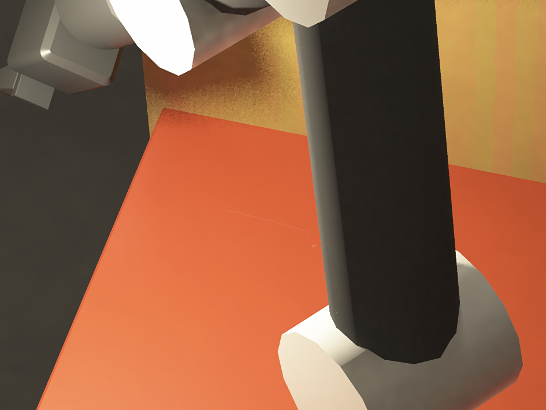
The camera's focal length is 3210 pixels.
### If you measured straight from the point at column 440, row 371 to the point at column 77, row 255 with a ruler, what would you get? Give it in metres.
~1.23 meters

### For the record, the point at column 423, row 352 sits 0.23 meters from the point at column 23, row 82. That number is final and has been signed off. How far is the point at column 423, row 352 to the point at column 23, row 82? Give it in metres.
0.23 meters

